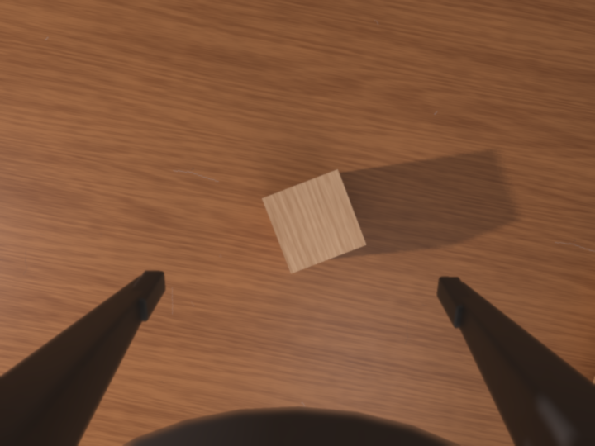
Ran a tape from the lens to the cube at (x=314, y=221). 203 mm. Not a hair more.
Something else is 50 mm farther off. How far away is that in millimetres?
253
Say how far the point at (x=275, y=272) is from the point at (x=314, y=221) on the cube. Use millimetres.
48
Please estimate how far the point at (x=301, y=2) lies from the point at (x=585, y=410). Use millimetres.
217
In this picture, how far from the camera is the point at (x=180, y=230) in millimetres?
238
